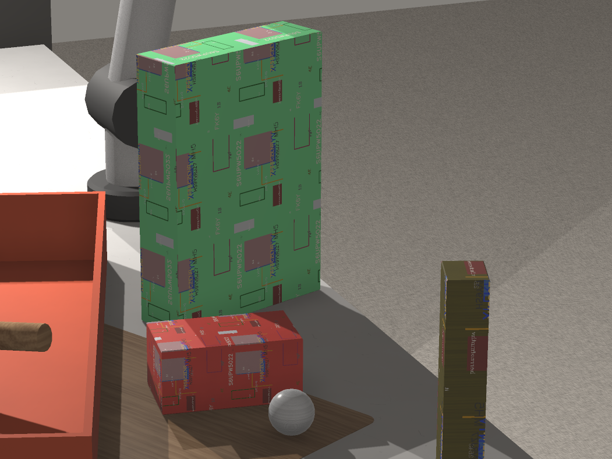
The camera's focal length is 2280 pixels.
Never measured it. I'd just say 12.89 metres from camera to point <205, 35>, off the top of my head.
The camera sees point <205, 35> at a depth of 6.81 metres.
